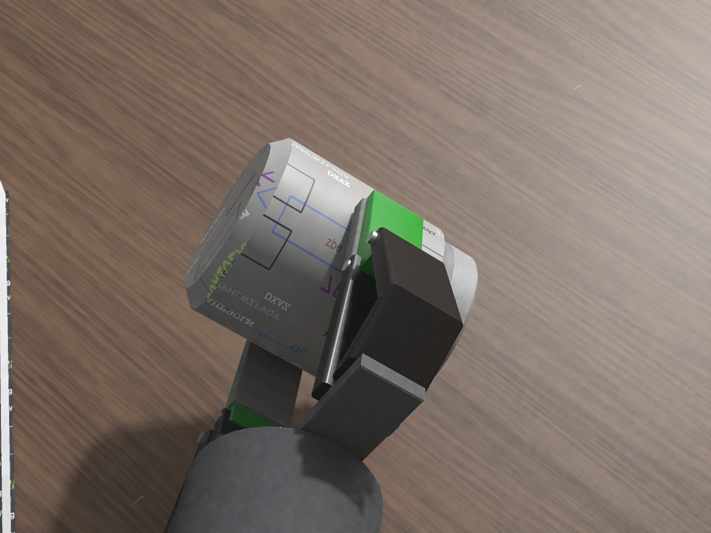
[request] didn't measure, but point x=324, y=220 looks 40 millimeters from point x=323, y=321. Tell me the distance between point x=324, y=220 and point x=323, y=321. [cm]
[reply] 3.7 cm
